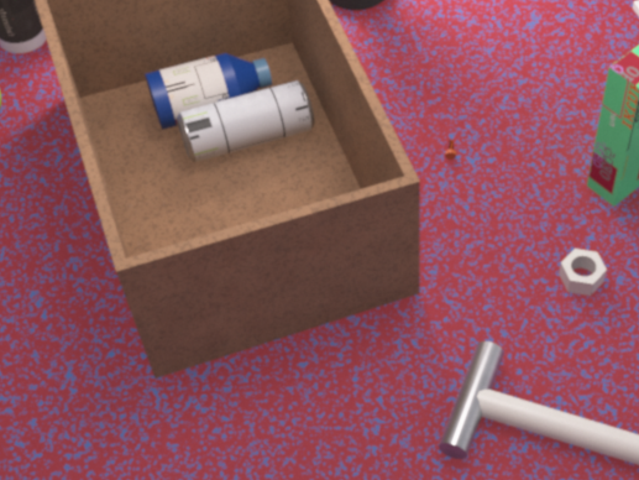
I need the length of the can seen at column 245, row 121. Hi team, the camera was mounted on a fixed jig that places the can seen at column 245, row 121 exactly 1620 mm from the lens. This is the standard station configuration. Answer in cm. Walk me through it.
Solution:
Distance from the camera = 162.0 cm (from the question)
Edges: (181, 138), (310, 104)
Size in the image = √((310 - 181)² + (138 - 104)²) = 133 px
Focal length ≈ 1160 px
True size = distance from the camera × size in the image / focal length = 162.0 × 133 / 1160 = 18.6 cm
